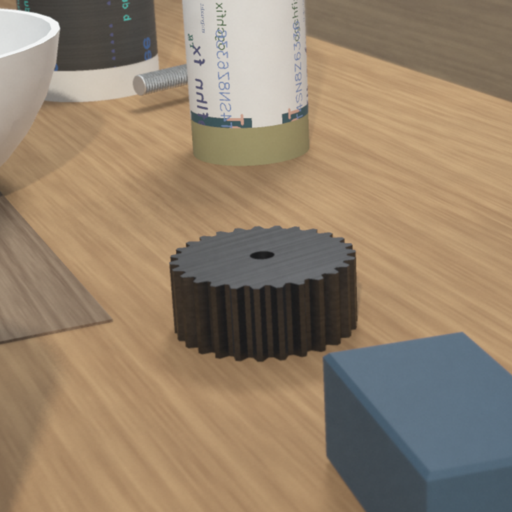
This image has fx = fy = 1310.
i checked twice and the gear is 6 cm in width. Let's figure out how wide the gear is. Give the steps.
True size ≈ 6.0 cm (as stated)
Answer: 6.0 cm
